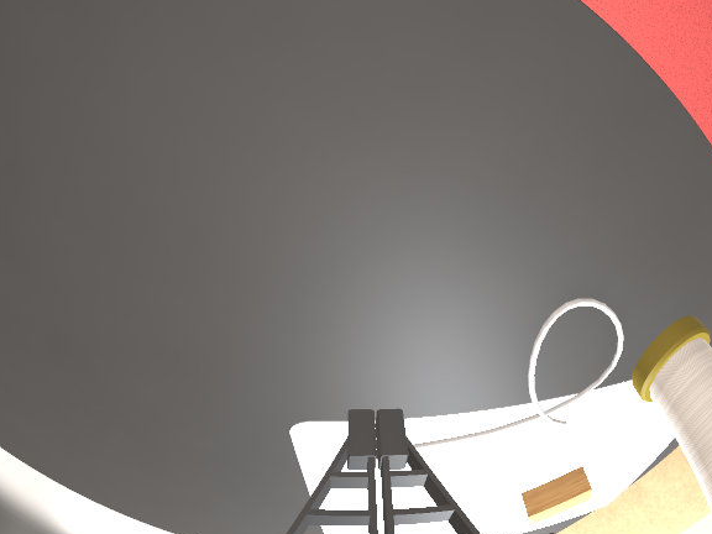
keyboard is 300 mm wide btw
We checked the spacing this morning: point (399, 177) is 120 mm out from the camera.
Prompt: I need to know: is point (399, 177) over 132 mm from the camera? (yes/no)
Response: no

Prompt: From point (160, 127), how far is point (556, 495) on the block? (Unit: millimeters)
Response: about 392 mm

